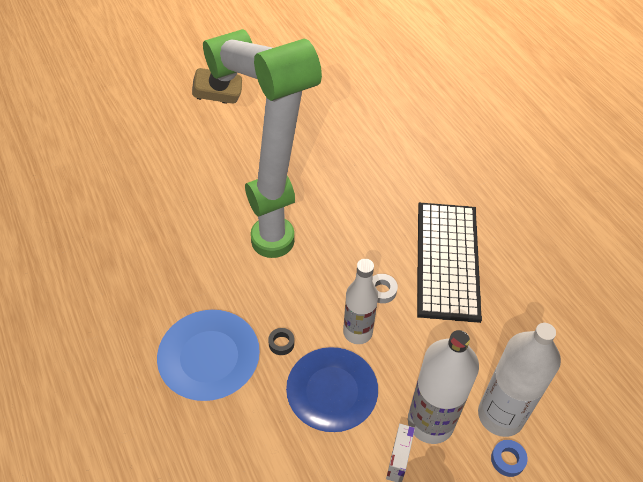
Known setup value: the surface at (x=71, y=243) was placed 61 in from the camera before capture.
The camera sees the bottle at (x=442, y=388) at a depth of 44 in.
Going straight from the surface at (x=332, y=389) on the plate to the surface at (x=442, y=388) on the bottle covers 12 in.
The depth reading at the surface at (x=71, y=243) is 61 in.
